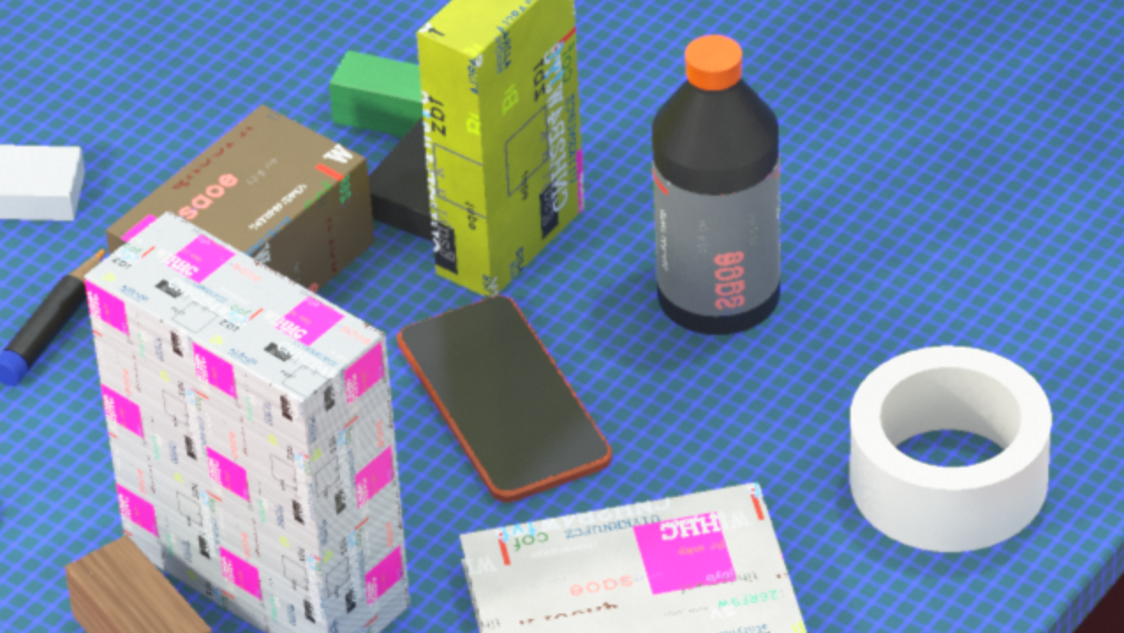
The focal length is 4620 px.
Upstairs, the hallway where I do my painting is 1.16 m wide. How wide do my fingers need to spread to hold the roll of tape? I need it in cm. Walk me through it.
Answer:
Depth ~ 244.1 cm
Opposite edges: (851, 449), (1049, 449)
Apparent size = 1049 - 851 = 198 px
Actual size = depth * apparent size / focal length = 244.1 * 198 / 4620 = 10.5 cm
